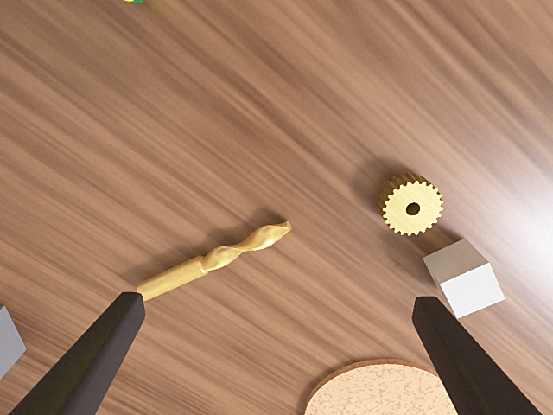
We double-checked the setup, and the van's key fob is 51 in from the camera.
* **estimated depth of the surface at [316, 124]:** 6 in
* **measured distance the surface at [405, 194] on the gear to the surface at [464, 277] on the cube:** 1.8 in
